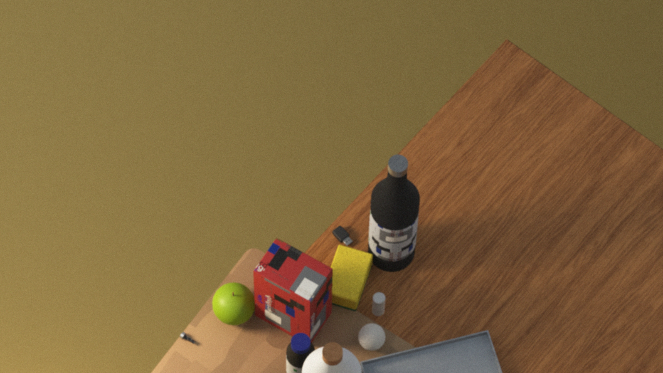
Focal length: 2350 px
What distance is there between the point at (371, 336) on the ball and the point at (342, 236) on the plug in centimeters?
20 cm

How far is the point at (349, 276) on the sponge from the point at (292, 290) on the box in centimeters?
18 cm

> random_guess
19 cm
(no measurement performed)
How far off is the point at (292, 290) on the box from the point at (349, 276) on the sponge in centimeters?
18 cm

